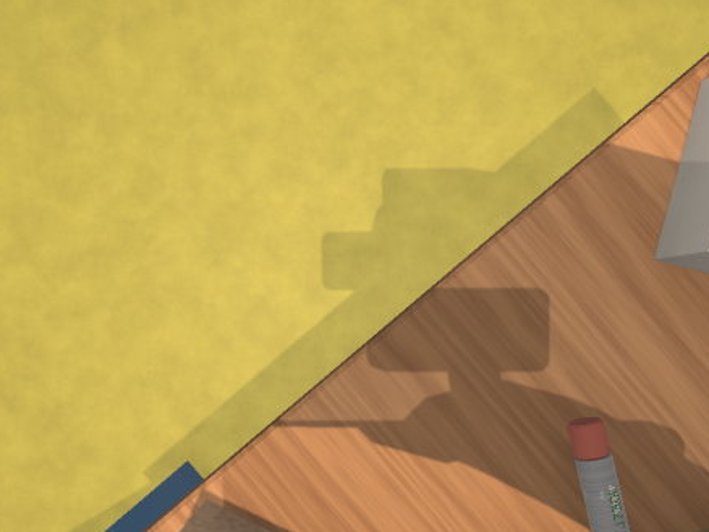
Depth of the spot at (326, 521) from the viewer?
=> 9.3 inches
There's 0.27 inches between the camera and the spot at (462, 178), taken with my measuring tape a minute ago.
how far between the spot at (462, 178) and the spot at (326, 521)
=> 39.8 inches
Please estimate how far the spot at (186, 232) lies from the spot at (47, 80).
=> 15.7 inches
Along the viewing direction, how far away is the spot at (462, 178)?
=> Roughly 46.8 inches. The 0.27 inches figure must have the wrong number or unit.
